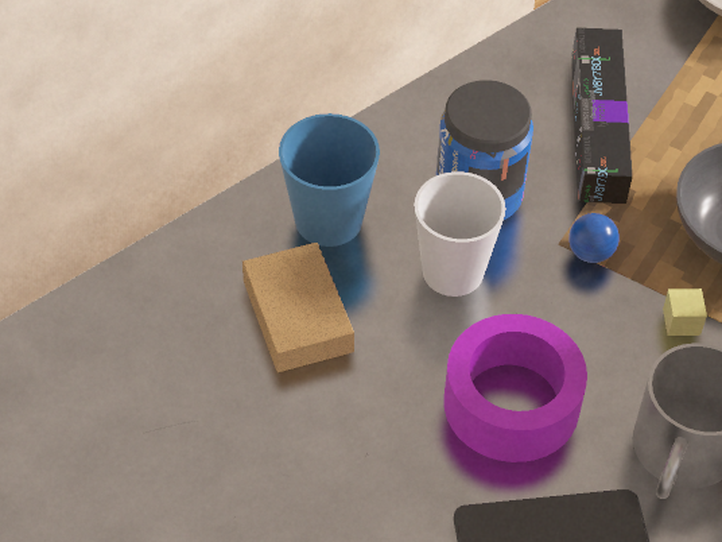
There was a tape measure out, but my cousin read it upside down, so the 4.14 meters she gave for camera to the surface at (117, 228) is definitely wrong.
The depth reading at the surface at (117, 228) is 2.02 meters.
